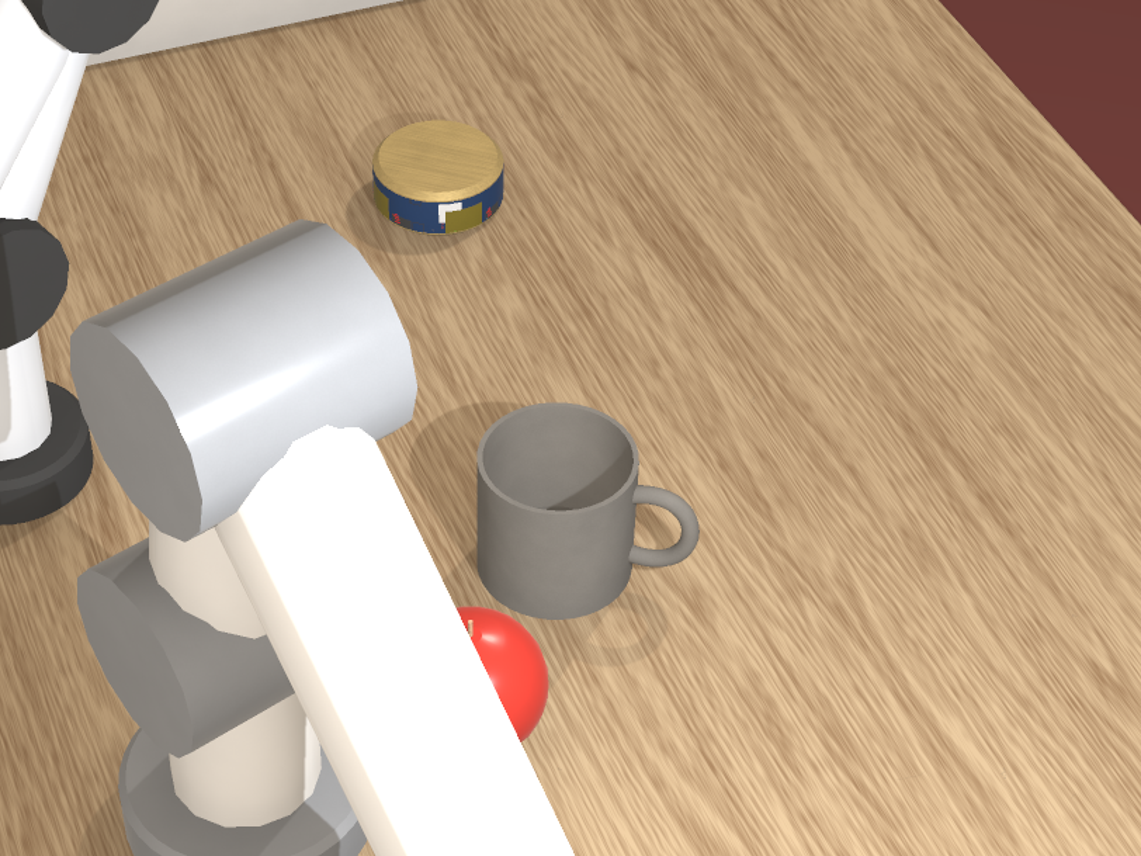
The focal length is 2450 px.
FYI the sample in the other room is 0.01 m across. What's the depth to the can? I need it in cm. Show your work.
True size ≈ 8.3 cm
Opposite edges: (373, 177), (502, 177)
Apparent size = 502 - 373 = 129 px
Distance from the camera = focal length · true size / apparent size = 2450 · 8.3 / 129 = 157.6 cm
